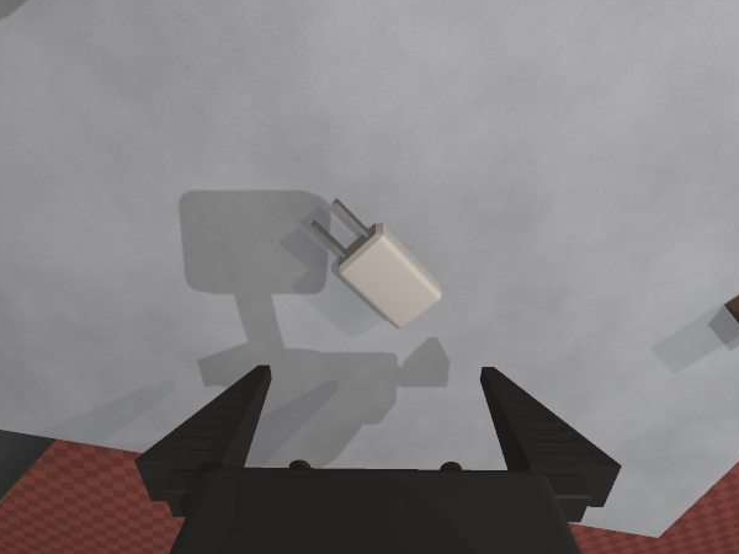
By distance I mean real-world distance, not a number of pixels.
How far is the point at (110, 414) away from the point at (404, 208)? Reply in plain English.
They're about 19.7 cm apart.

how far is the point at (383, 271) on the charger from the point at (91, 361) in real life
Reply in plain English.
approx 16 cm

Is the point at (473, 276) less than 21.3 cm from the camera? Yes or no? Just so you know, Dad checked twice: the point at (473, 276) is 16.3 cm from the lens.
yes

